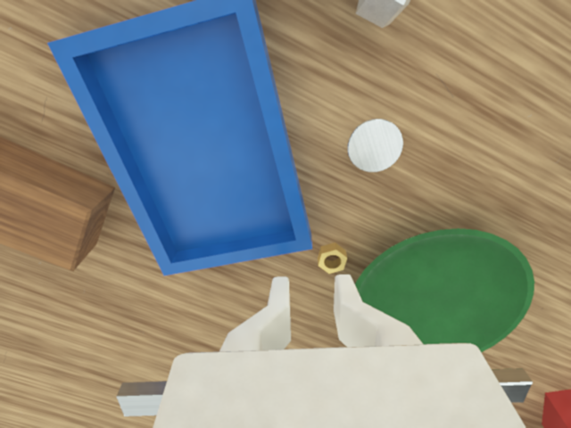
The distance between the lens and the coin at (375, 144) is 15.4 centimeters.
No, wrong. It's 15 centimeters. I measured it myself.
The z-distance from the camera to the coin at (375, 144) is 15 centimeters.
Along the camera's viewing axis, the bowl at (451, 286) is 18.3 centimeters out.
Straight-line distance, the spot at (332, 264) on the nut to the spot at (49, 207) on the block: 12.5 centimeters.
